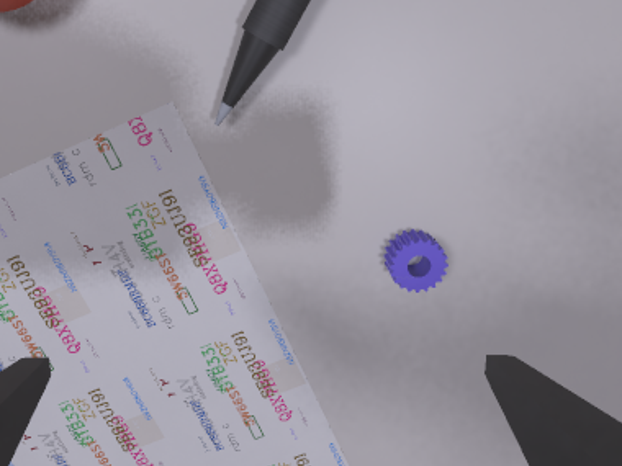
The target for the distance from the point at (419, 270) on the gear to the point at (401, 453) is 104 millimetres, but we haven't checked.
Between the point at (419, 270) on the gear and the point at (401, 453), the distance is 92 millimetres.
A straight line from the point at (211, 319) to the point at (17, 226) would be 85 millimetres long.
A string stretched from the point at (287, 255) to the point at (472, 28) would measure 109 millimetres.
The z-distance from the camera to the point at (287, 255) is 225 millimetres.
